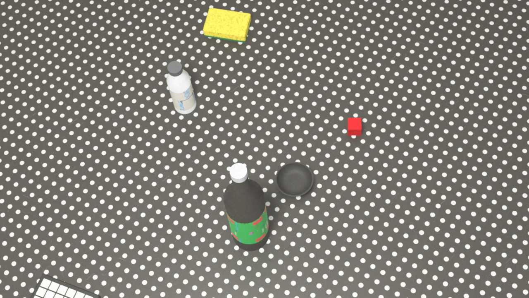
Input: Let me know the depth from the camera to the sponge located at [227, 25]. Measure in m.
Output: about 1.97 meters
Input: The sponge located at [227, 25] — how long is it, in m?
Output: about 0.1 meters
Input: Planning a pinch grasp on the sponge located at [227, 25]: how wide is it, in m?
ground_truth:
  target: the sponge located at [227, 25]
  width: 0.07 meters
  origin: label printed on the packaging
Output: 0.07 meters
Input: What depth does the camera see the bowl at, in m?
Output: about 1.87 meters
